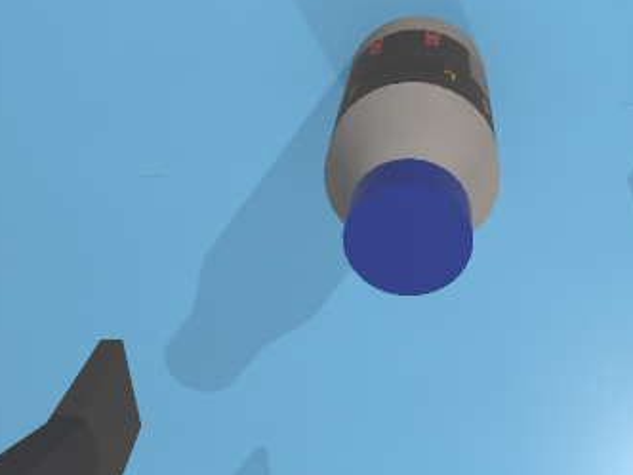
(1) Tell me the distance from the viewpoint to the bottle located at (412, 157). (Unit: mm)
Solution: 196
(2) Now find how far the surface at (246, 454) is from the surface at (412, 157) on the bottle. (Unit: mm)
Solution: 222
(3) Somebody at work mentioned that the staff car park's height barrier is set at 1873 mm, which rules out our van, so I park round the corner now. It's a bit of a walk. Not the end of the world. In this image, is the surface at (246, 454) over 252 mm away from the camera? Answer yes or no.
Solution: yes
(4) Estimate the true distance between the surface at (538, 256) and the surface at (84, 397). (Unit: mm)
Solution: 209
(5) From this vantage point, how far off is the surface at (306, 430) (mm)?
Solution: 367
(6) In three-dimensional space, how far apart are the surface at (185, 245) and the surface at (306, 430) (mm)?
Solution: 101
